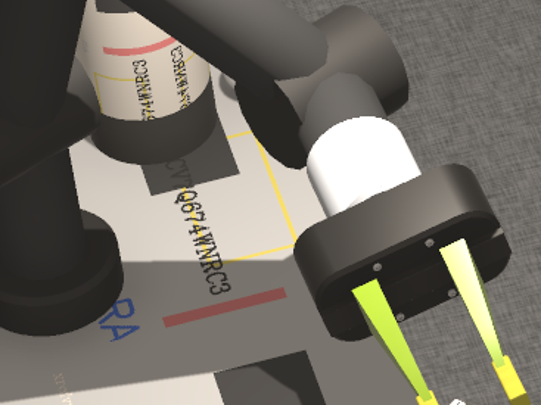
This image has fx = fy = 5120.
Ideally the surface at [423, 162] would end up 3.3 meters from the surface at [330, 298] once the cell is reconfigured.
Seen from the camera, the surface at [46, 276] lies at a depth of 3.33 meters.
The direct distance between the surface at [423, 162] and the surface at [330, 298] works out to 1.65 meters.
